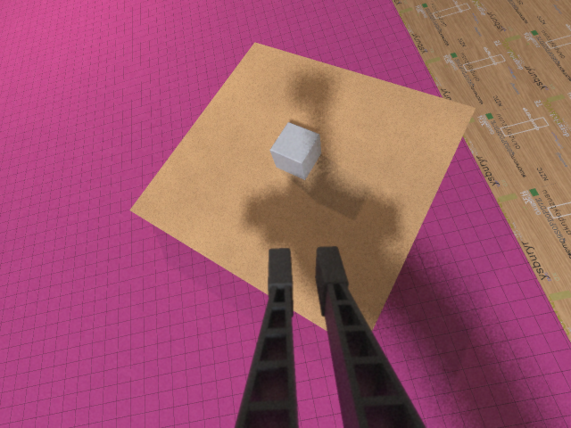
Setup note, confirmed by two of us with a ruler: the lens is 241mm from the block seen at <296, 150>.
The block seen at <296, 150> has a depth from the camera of 241mm.
